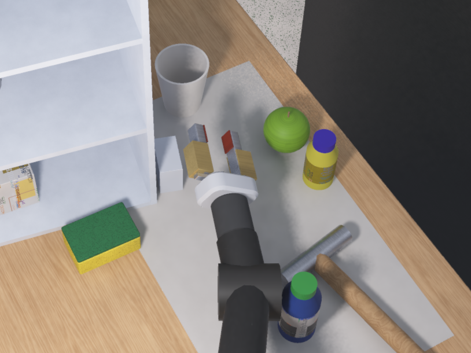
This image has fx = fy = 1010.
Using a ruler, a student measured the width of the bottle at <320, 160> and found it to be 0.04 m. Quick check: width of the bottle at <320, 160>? 0.04 m
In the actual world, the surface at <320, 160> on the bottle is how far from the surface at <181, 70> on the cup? About 0.25 m
